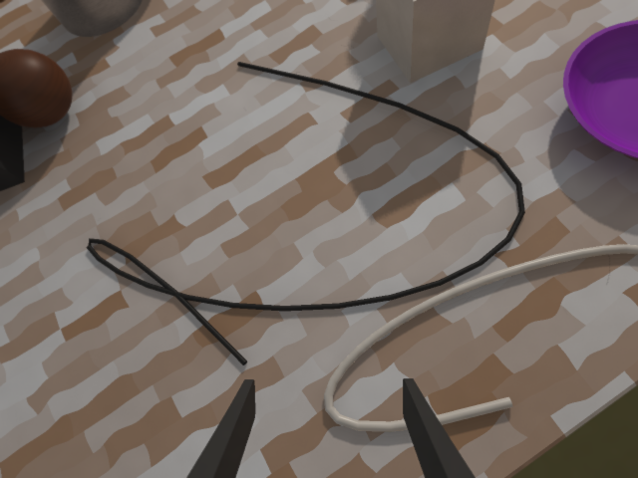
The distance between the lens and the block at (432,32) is 279 mm.
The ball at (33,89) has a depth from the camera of 313 mm.
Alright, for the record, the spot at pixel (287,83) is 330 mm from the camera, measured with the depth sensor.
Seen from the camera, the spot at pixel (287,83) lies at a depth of 330 mm.
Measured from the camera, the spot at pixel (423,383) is 238 mm away.
